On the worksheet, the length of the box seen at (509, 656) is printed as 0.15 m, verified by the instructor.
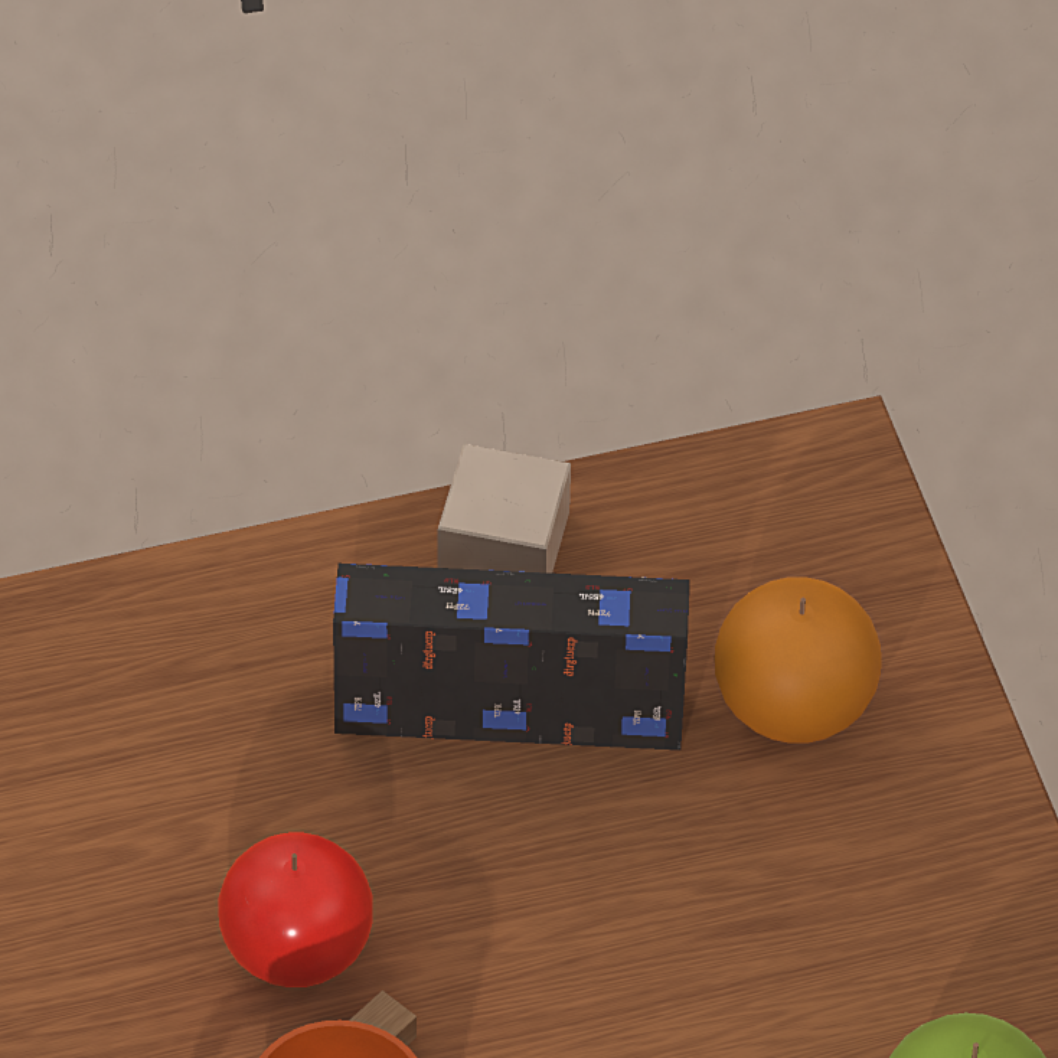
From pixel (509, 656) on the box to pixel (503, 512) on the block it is 0.1 m.
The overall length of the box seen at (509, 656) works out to 0.15 m.
